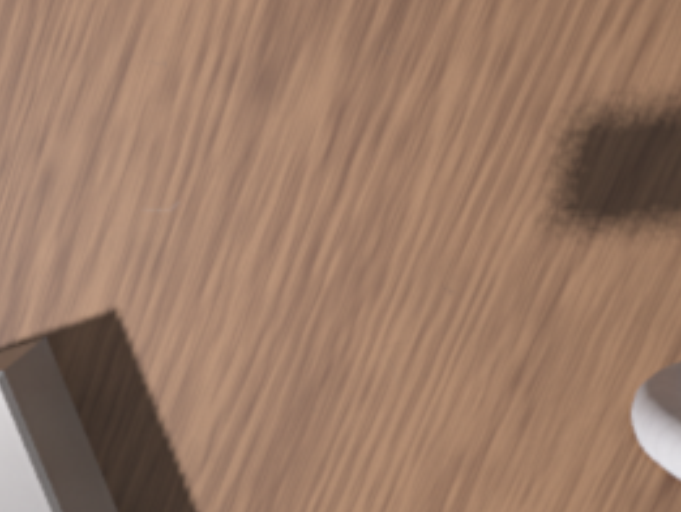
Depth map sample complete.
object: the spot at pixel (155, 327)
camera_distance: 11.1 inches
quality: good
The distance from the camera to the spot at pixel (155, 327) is 11.1 inches.
